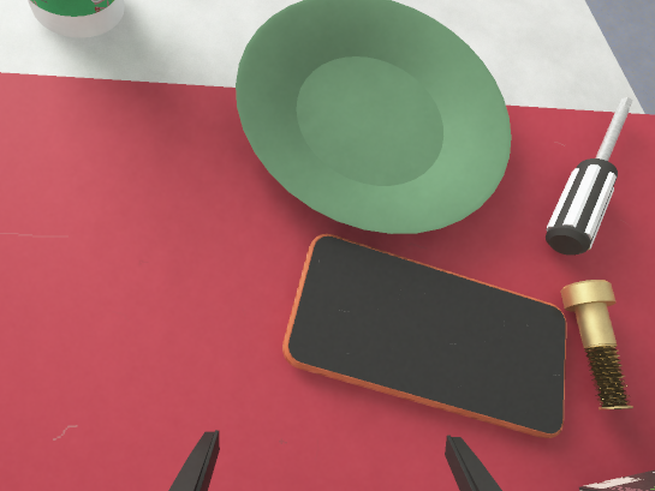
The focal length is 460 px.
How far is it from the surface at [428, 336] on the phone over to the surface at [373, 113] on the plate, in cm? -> 13.9 centimetres
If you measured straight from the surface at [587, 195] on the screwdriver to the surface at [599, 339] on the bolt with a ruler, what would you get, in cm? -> 8.4 centimetres
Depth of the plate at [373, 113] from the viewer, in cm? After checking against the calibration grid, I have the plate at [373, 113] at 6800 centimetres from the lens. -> 6800 centimetres can't be right. It looks like about 28.7 centimetres.
